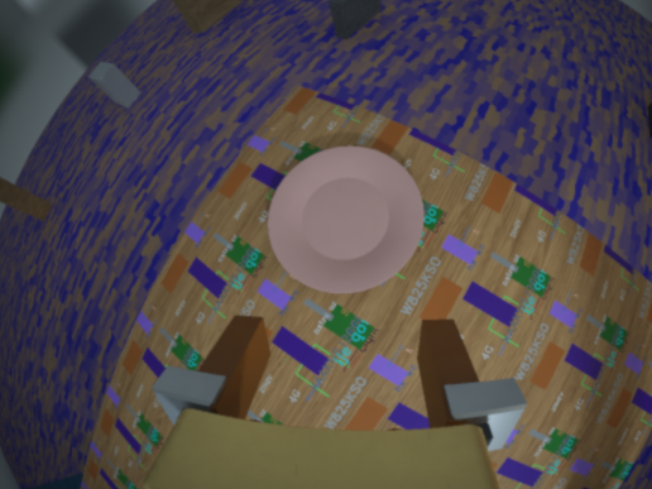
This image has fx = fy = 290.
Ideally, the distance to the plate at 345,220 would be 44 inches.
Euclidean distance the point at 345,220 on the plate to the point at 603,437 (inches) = 19.2
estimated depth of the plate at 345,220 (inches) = 14.4
